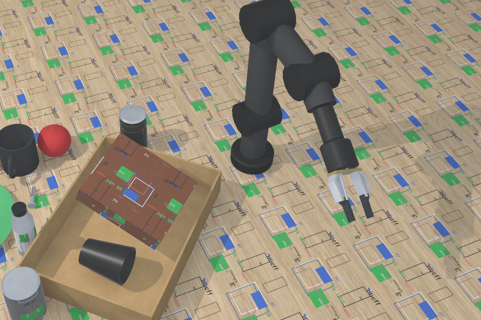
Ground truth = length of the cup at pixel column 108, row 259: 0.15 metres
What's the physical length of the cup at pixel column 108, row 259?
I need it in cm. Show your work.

Real span = 15.0 cm (given)
No estimate is needed, so the answer is 15.0 cm.
